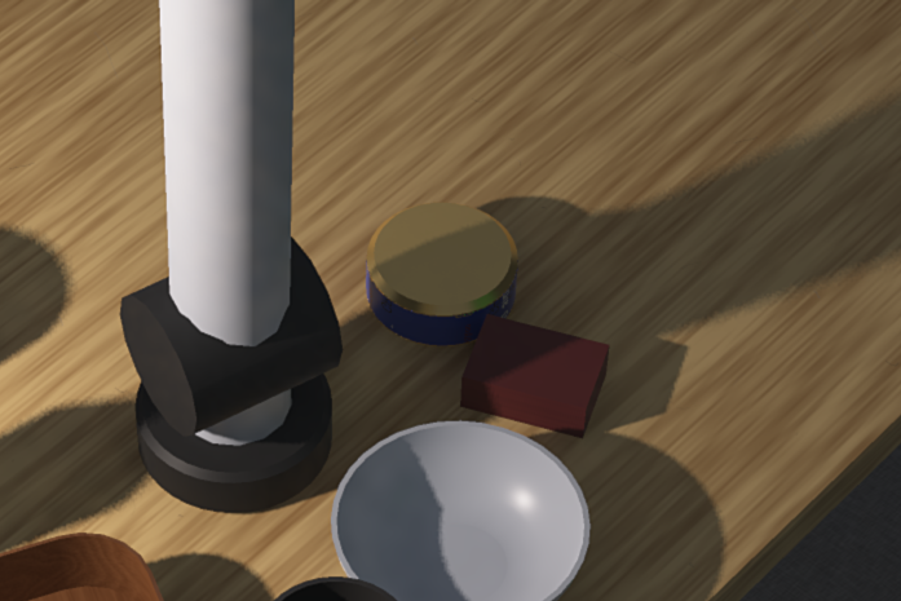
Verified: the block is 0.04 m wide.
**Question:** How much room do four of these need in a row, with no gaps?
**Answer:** 0.16 m

